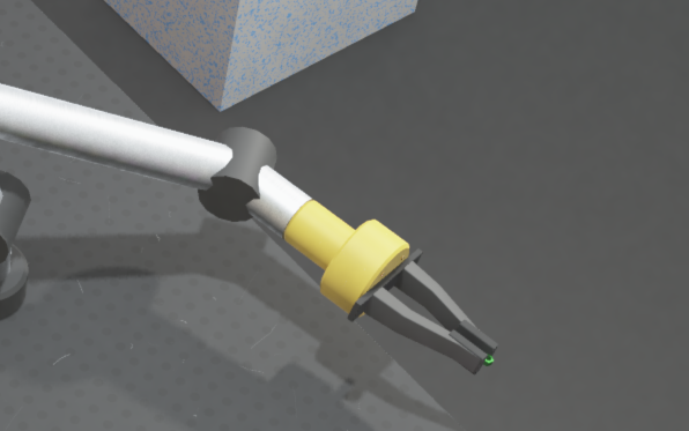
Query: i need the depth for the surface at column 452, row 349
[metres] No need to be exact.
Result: approximately 1.7m
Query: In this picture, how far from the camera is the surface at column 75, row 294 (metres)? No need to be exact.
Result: approximately 1.8m
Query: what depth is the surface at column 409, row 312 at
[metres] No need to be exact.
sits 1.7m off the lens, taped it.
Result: 1.7m
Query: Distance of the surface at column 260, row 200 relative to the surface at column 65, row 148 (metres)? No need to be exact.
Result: approximately 0.2m
